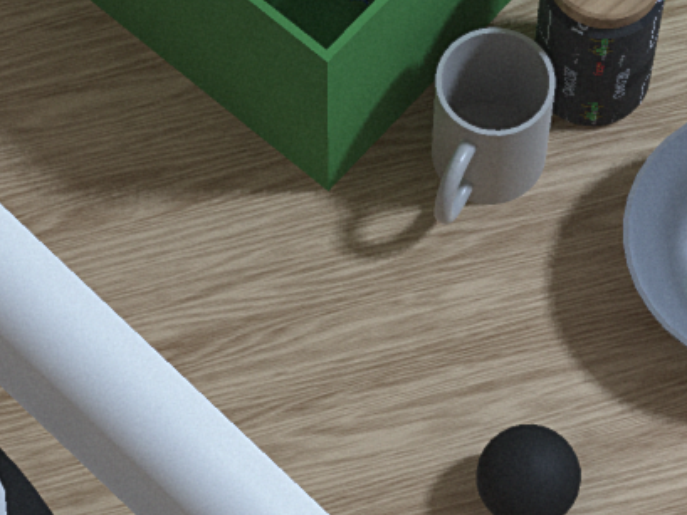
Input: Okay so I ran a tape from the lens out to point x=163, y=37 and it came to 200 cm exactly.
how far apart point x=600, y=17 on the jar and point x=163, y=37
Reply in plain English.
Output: It comes to 25 cm.
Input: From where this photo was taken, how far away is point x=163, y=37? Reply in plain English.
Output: It's 200 cm away.
